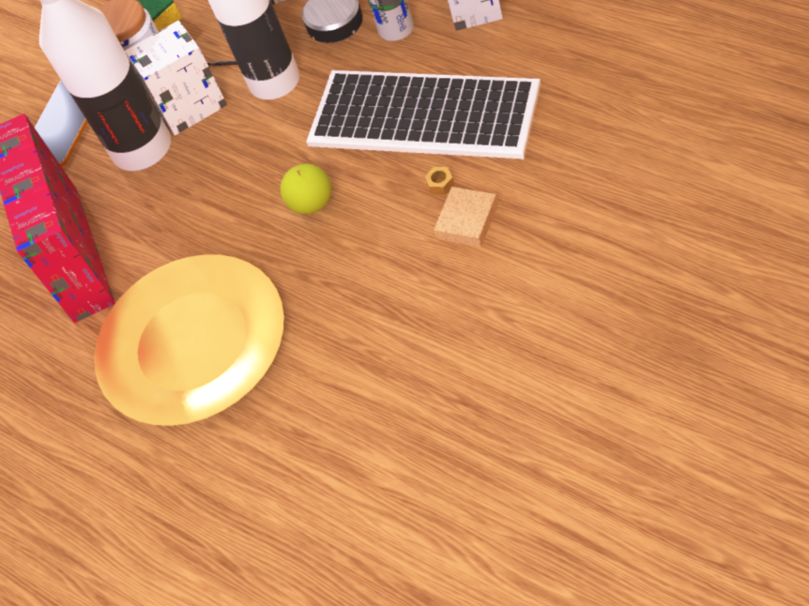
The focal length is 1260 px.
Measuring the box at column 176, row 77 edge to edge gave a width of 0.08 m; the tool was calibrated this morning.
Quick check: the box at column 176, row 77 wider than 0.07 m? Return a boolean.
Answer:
True
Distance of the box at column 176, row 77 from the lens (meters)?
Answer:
About 1.6 m
